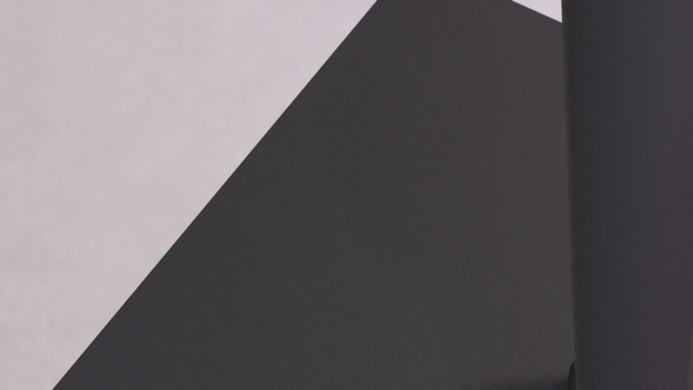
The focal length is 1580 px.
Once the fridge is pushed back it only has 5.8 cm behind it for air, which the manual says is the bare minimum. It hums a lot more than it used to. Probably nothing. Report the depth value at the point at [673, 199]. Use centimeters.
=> 51.1 centimetres
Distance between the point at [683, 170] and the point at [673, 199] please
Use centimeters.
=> 1.4 centimetres
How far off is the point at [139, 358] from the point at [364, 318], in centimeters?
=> 13.6 centimetres
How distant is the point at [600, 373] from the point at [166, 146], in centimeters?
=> 129.8 centimetres
